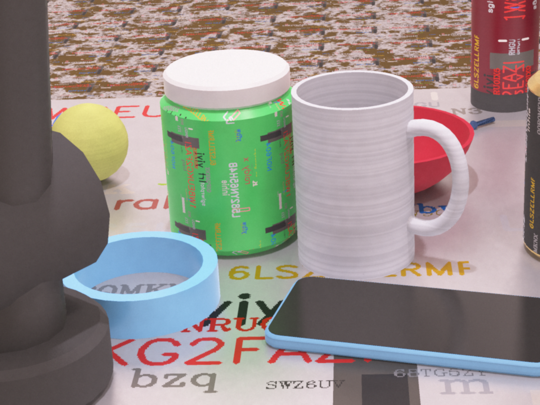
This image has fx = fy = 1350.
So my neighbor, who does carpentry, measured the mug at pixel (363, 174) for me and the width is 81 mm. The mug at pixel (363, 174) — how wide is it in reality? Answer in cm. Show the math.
Real size ≈ 8.1 cm (from the question)
There's nothing to calculate: the width is 8.1 cm.
